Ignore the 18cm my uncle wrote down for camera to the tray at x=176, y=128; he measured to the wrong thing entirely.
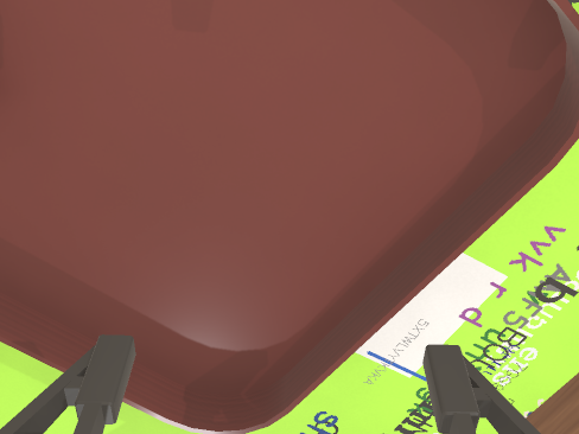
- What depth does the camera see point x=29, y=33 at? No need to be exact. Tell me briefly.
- Depth: 16cm.
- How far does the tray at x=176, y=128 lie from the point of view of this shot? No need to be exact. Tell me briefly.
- The tray at x=176, y=128 sits about 17cm away.
